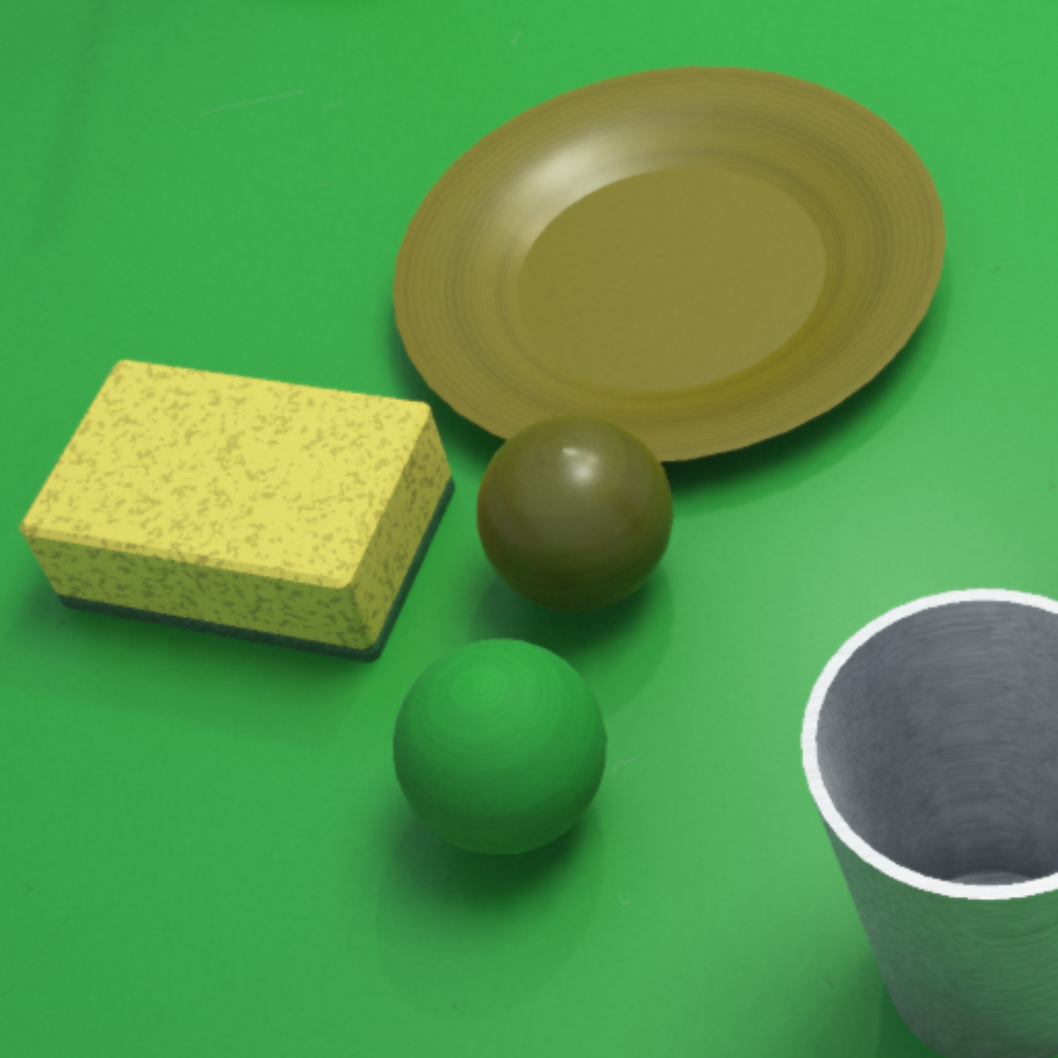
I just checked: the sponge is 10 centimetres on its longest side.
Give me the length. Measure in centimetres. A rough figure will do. 10 centimetres
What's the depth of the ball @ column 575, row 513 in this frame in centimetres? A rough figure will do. approximately 53 centimetres
